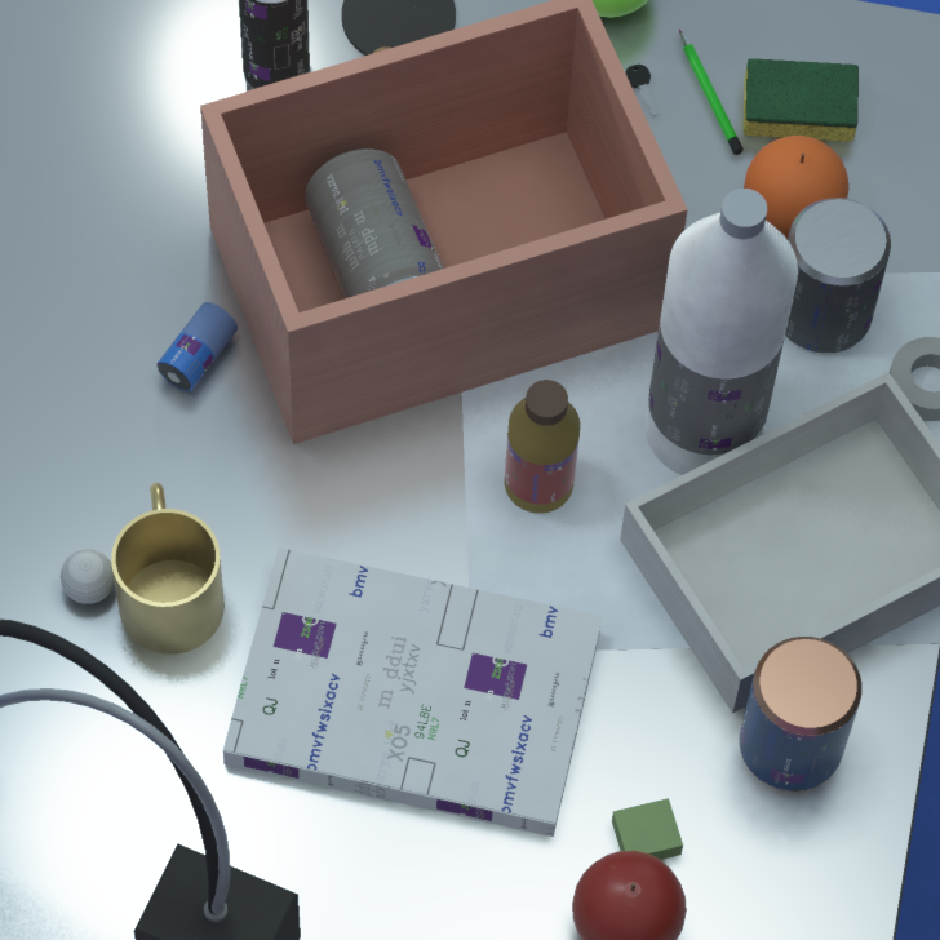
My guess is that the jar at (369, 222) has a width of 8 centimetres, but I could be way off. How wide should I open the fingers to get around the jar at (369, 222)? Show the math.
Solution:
Depth: about 253.5 cm
Edge pixels: (321, 240), (415, 201)
Size in the image = sqrt((415 - 321)^2 + (240 - 201)^2) = 102 px
Focal length: about 3410 px
Real size = depth * size in the image / focal length = 253.5 * 102 / 3410 = 7.6 cm
